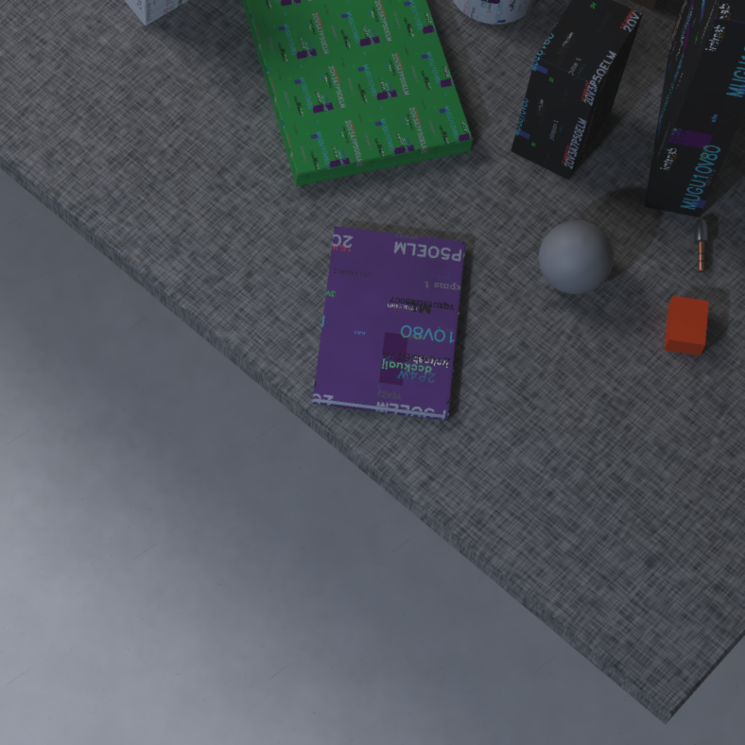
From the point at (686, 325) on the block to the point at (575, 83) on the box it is 0.24 m.
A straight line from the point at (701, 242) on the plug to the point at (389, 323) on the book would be 0.3 m long.
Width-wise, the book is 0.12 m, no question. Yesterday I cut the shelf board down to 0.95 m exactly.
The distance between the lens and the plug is 2.09 m.
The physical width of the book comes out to 0.12 m.
